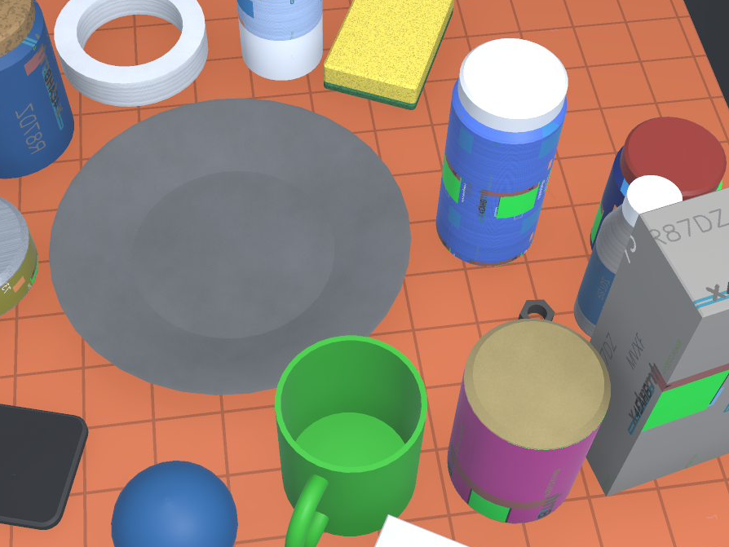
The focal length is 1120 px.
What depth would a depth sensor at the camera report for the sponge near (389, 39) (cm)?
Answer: 80.6 cm
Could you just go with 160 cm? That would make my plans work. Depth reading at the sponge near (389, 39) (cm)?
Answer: 80.6 cm
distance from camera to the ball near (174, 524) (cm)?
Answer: 56.5 cm
